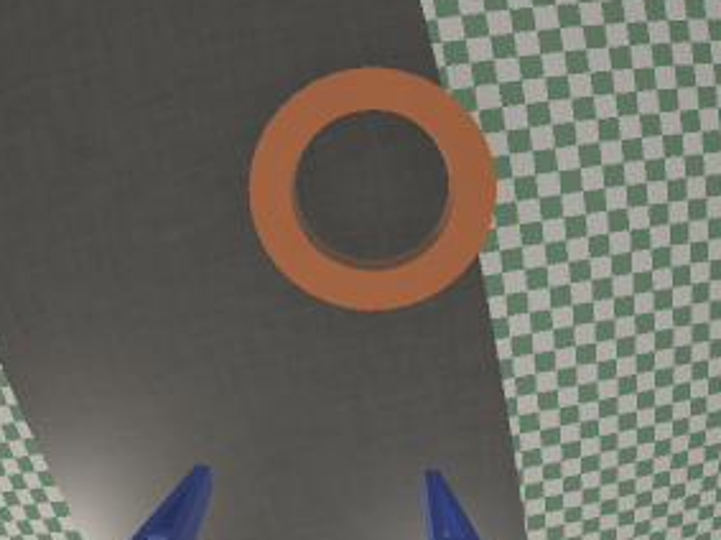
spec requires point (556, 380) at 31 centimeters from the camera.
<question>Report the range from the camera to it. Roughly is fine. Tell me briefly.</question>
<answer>It's roughly 35 centimeters from the lens.</answer>
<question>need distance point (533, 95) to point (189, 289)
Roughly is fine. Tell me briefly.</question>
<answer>Somewhere around 20 centimeters.</answer>
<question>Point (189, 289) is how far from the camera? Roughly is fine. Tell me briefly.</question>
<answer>About 34 centimeters.</answer>
